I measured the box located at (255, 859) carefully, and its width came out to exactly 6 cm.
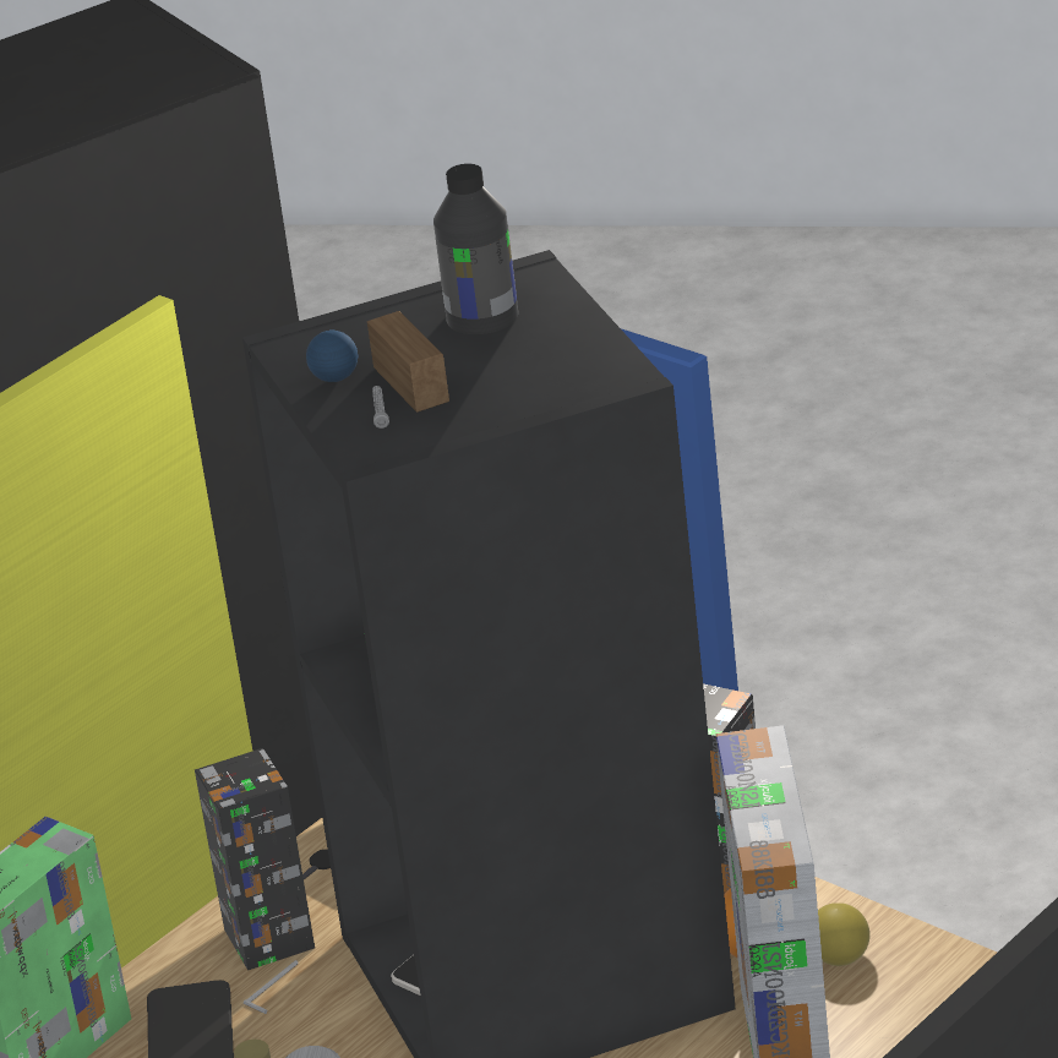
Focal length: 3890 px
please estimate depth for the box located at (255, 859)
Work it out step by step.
Real span ≈ 6.0 cm (your figure)
Opposite edges: (213, 867), (298, 851)
Apparent span = √((298 − 213)² + (867 − 851)²) = 86 px
Depth = focal length × real span / apparent span = 3890 × 6.0 / 86 = 271.4 cm
